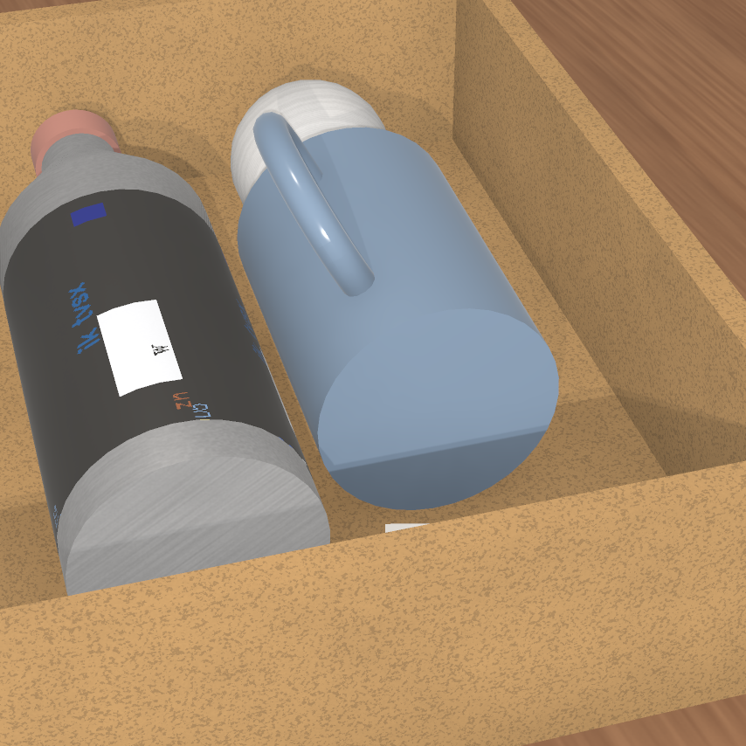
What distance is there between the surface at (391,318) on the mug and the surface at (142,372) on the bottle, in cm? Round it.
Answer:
7 centimetres.
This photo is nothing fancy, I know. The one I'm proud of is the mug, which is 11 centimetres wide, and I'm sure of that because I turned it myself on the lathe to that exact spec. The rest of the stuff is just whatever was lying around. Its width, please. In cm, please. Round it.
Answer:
11 centimetres.
